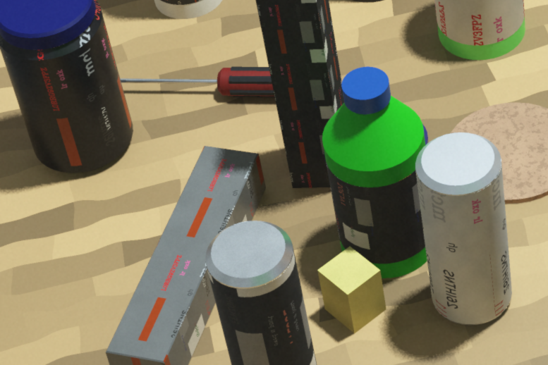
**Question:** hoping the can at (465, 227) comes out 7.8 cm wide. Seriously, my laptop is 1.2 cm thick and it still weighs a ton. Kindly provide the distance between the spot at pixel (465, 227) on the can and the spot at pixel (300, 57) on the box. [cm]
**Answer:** 17.2

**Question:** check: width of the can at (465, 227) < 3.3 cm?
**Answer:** no

